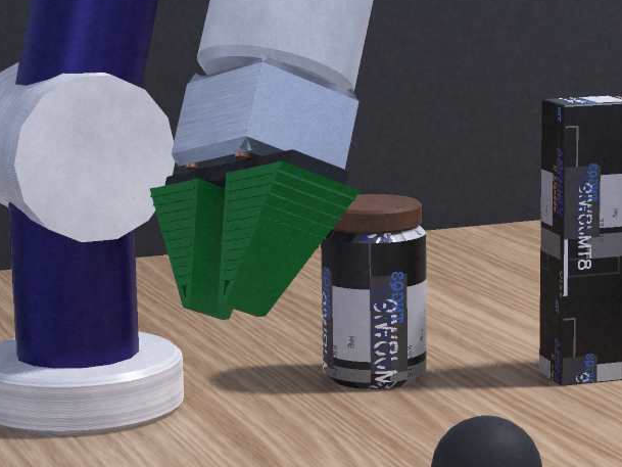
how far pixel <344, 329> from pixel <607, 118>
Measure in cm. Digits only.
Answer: 21.3
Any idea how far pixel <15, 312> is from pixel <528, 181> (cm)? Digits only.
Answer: 71.5
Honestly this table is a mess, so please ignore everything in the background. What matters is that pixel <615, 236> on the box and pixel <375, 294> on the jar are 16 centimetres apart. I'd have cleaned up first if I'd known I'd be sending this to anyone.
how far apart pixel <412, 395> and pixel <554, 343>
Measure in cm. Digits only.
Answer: 10.2
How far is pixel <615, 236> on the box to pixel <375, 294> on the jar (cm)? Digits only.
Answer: 16
